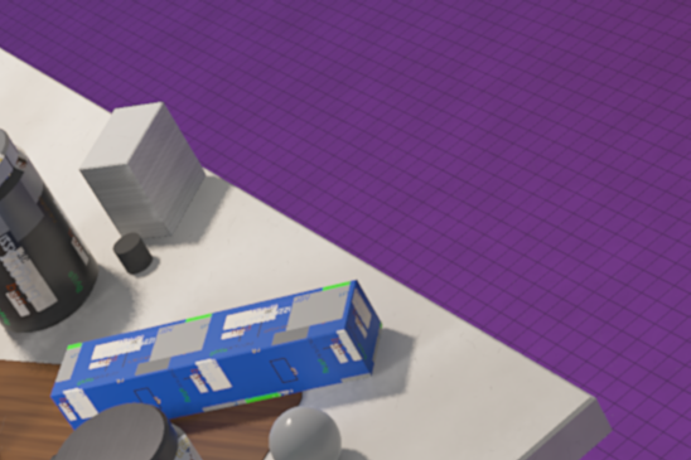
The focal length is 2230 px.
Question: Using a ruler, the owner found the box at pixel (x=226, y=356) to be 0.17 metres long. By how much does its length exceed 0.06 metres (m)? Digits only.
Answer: 0.11

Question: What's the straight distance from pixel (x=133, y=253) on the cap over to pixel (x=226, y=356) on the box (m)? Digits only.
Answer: 0.16

